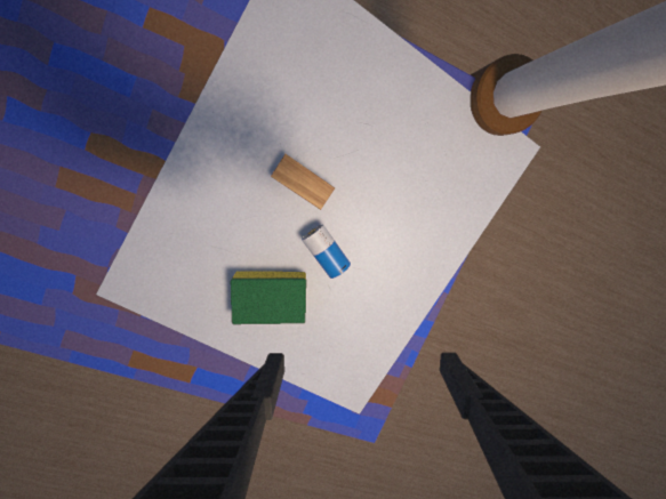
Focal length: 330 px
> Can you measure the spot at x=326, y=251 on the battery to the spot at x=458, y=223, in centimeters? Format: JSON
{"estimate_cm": 18.6}
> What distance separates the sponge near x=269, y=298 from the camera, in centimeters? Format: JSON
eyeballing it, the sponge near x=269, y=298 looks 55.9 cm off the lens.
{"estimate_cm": 39.5}
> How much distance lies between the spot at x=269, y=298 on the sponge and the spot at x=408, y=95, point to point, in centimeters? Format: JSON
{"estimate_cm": 29.7}
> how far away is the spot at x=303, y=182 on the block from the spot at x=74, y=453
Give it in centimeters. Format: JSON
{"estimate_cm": 147.1}
